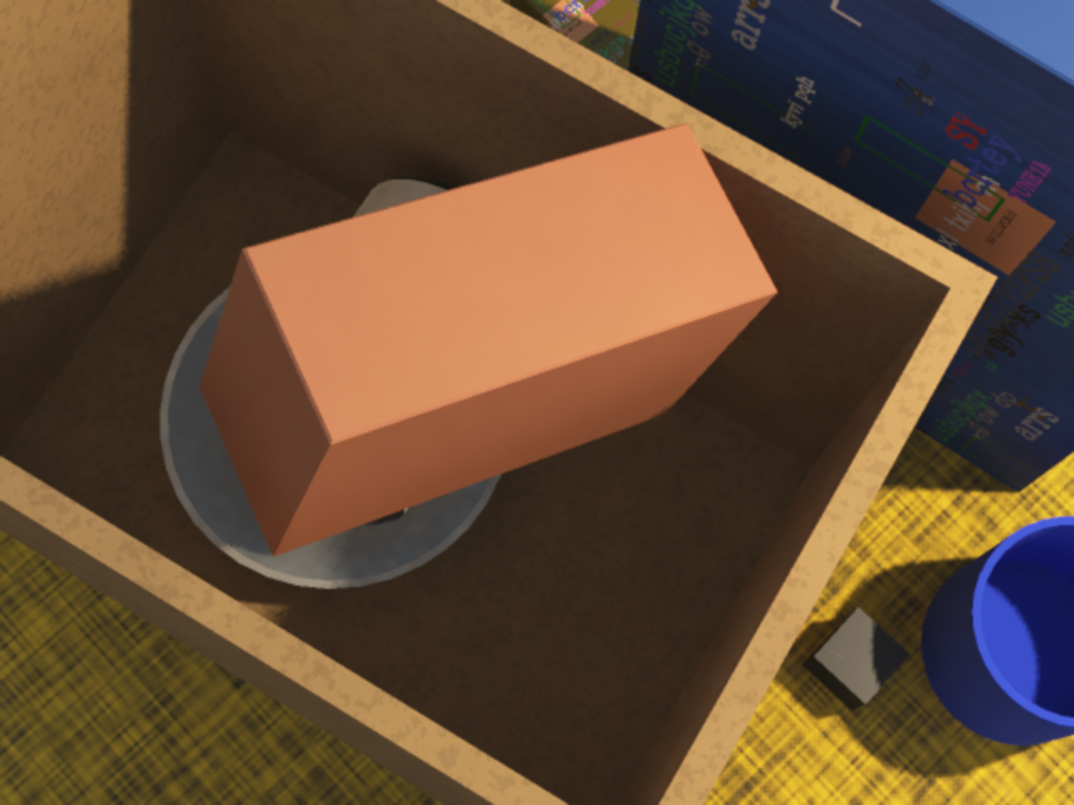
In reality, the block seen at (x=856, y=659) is 27 millimeters wide.
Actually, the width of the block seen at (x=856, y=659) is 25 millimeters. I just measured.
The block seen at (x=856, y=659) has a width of 25 millimeters.
